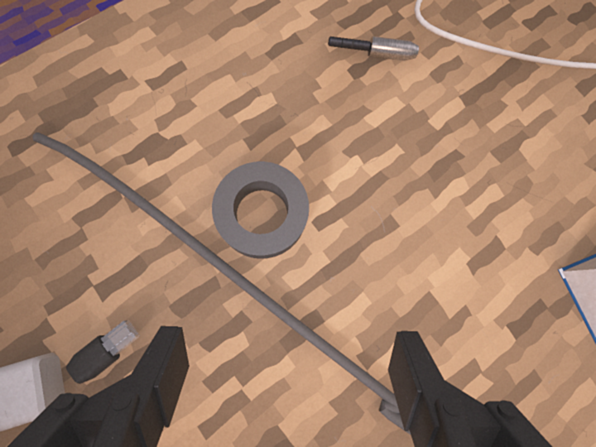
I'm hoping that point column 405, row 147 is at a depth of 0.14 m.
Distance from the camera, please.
0.23 m.
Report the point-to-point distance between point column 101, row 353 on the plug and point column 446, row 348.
0.2 m.
